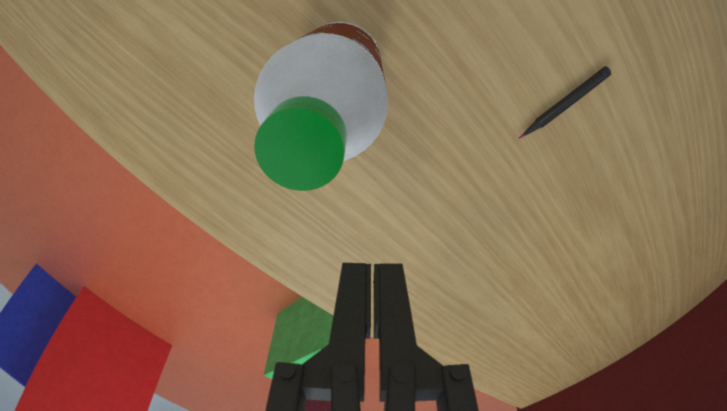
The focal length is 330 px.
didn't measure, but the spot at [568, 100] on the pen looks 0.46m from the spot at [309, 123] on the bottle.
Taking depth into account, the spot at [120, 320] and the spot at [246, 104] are 2.75m apart.
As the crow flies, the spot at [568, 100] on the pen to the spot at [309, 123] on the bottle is 0.25m.
